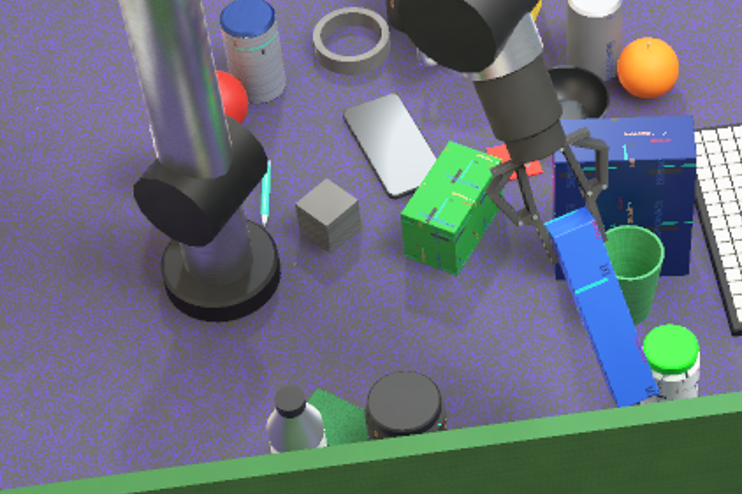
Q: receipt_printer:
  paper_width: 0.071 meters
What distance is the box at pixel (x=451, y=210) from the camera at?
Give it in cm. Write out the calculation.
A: Physical size ≈ 14.4 cm
Edge pixels: (419, 260), (486, 153)
Size in the image = √((486 − 419)² + (260 − 153)²) = 126 px
Focal length ≈ 2040 px
Depth = focal length × physical size / size in the image = 2040 × 14.4 / 126 = 233.1 cm
